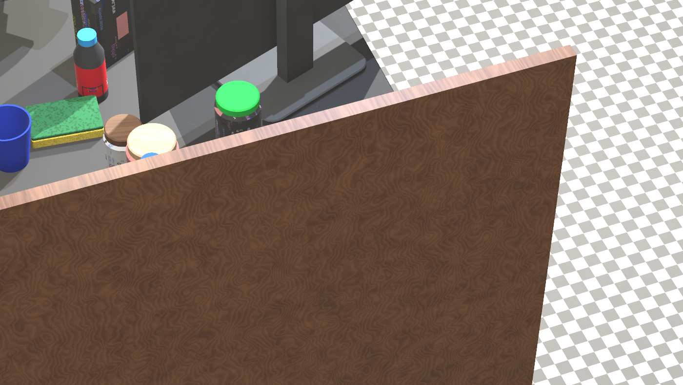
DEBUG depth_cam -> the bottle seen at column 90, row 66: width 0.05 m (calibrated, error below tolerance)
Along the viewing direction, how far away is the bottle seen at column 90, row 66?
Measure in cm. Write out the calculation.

Real span ≈ 5.0 cm, as given
Edge pixels: (74, 67), (105, 64)
Span in the image = √((105 − 74)² + (67 − 64)²) = 31 px
Focal length ≈ 2020 px
Distance from the camera = focal length × real span ÷ span in the image = 2020 × 5.0 ÷ 31 = 325.8 cm
